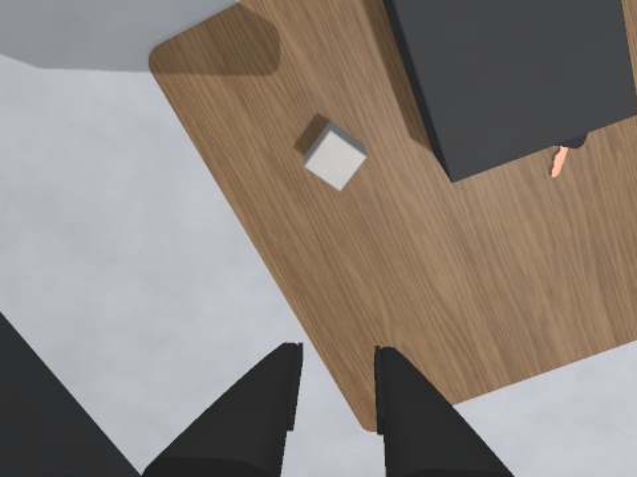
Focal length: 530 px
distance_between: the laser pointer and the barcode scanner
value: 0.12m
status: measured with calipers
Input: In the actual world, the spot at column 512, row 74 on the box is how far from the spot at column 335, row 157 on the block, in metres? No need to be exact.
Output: 0.12m.
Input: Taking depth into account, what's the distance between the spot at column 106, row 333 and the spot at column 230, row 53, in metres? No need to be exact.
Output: 0.26m.
